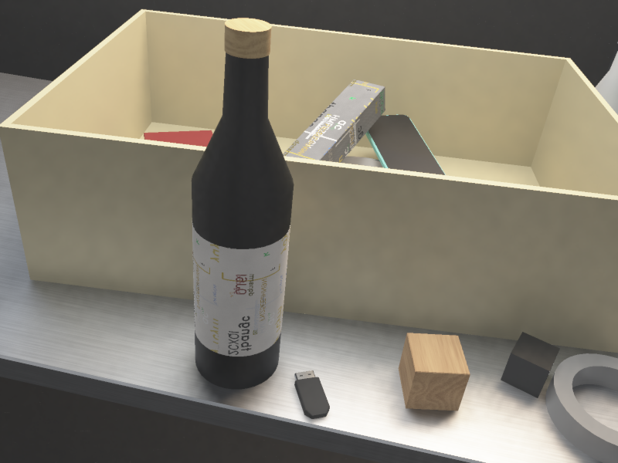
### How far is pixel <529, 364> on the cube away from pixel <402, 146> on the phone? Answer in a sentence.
The vector from pixel <529, 364> on the cube to pixel <402, 146> on the phone has a length of 14.6 in.

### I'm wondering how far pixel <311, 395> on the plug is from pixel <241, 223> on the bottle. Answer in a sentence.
The 3D distance between pixel <241, 223> on the bottle and pixel <311, 395> on the plug comes to 7 in.

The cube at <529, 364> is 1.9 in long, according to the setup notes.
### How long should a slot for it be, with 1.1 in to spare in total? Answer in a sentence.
It works out to 3 in.

